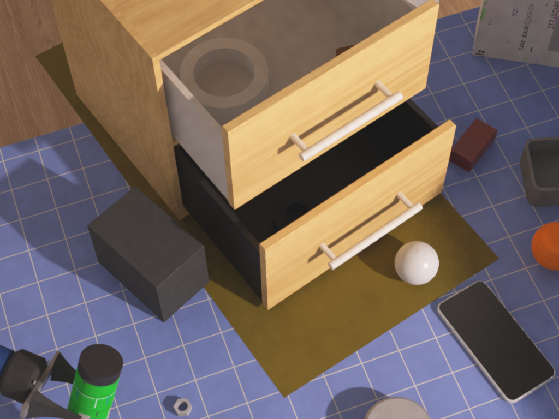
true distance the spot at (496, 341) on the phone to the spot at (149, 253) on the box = 0.4 m
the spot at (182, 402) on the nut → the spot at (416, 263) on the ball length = 0.3 m
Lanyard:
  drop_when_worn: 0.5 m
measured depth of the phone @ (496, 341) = 1.4 m
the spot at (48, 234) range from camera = 1.5 m
